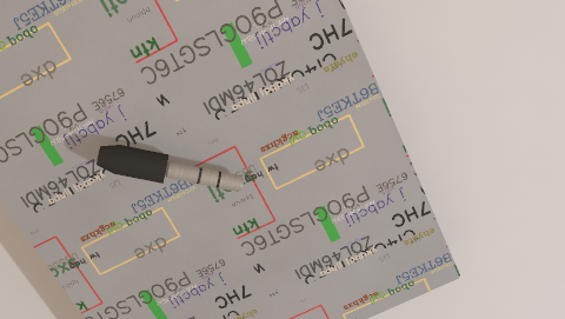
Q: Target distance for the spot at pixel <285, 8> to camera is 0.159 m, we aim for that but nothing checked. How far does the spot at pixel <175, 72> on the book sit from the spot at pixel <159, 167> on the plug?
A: approximately 0.036 m
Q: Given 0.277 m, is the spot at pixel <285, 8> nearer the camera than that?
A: yes
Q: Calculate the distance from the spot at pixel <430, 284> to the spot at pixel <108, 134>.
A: approximately 0.149 m
